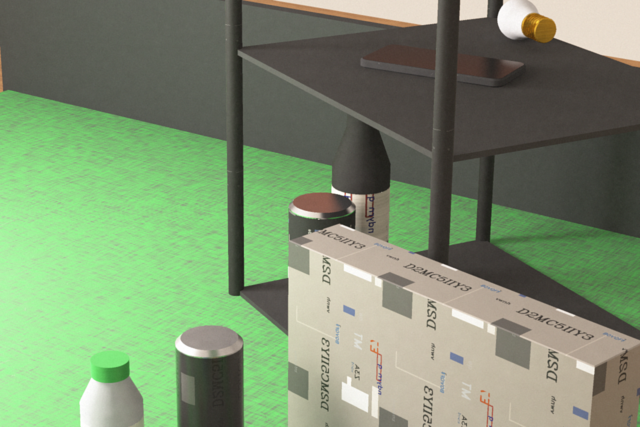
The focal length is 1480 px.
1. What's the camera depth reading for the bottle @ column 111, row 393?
113.6 centimeters
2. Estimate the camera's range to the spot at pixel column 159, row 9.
204.5 centimeters
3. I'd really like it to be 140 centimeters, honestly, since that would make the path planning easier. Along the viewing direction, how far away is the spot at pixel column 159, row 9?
204.5 centimeters
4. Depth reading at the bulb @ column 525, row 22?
146.9 centimeters
